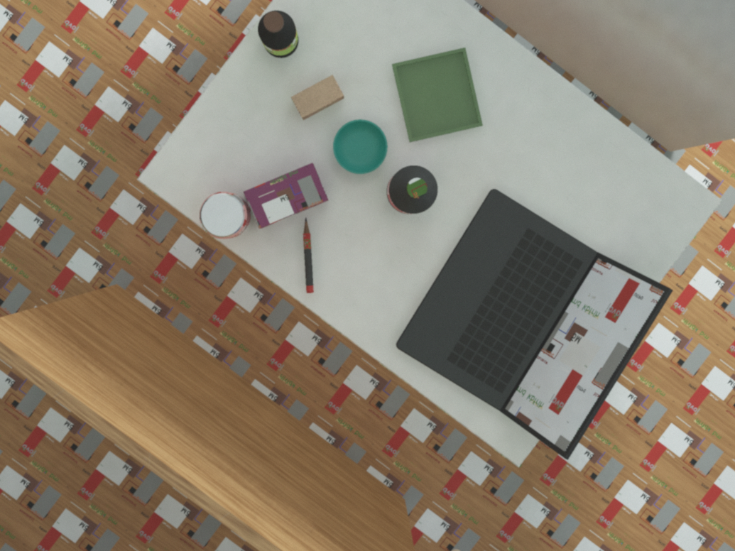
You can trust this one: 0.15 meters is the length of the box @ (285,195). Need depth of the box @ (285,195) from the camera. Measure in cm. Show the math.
Actual size ≈ 15.0 cm (as stated)
Opposite edges: (251, 210), (320, 181)
Apparent size = sqrt((320 - 251)^2 + (210 - 181)^2) = 75 px
Focal length ≈ 1410 px
Depth = focal length * actual size / apparent size = 1410 * 15.0 / 75 = 282.0 cm
